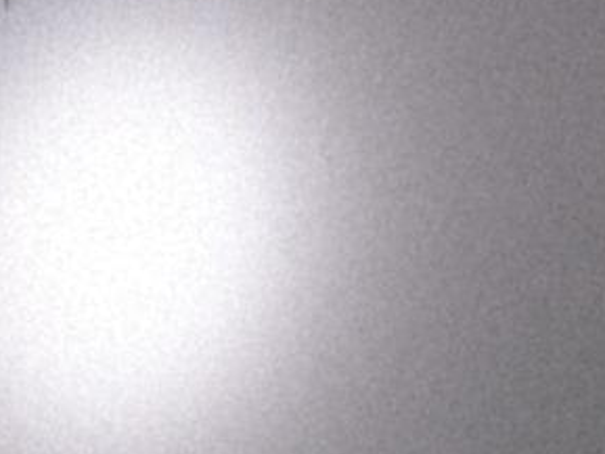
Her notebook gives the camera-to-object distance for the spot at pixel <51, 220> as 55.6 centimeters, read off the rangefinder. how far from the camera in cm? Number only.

55.6

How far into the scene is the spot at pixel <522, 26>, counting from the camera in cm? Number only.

48.1

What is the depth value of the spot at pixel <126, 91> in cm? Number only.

50.6

